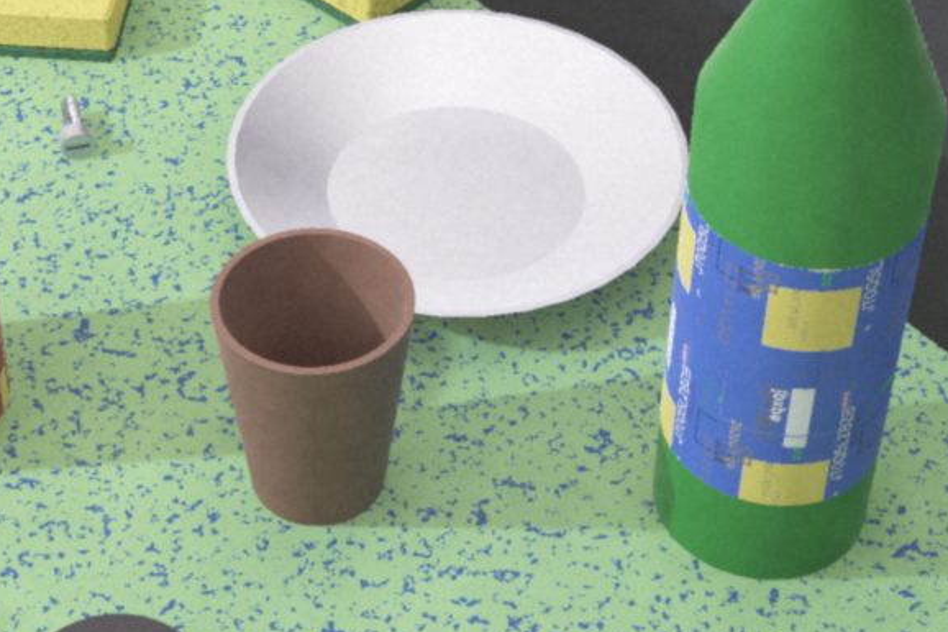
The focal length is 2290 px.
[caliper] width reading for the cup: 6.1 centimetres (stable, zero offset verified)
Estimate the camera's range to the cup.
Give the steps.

Real size = 6.1 cm (from the question)
Edges: (232, 396), (406, 354)
Size in the image = √((406 - 232)² + (396 - 354)²) = 179 px
Distance = focal length × real size / size in the image = 2290 × 6.1 / 179 = 78.0 cm
